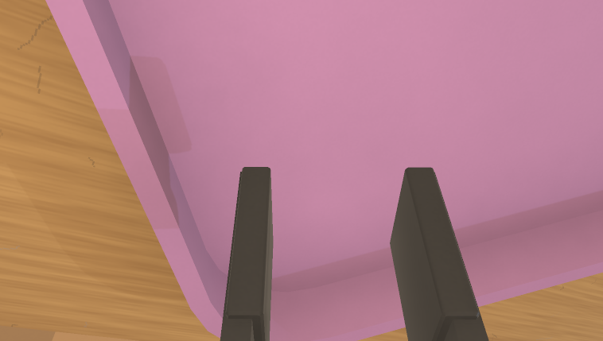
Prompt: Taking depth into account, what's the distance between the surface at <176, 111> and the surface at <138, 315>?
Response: about 8.5cm

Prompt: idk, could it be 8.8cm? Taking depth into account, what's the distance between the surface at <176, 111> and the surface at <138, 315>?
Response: about 8.5cm

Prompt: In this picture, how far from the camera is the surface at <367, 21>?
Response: about 12.5cm

